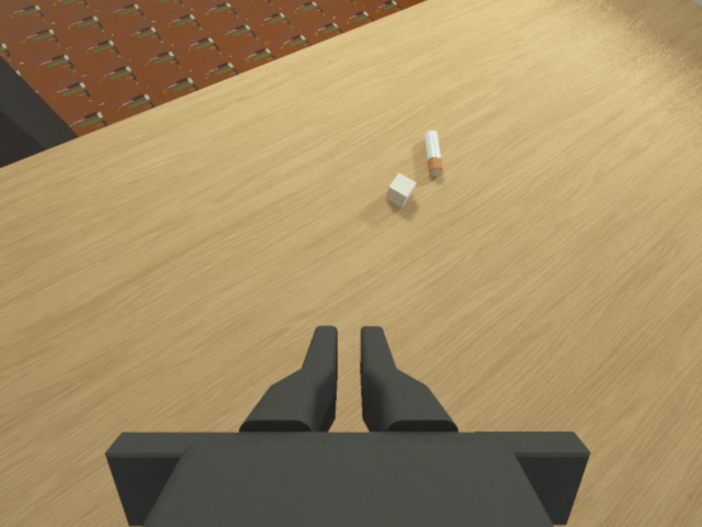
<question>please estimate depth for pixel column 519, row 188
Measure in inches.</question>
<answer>17.5</answer>
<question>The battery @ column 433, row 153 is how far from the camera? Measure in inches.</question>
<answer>17.1</answer>
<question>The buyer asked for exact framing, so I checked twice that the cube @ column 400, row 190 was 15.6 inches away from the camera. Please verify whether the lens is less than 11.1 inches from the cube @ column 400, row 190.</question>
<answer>no</answer>
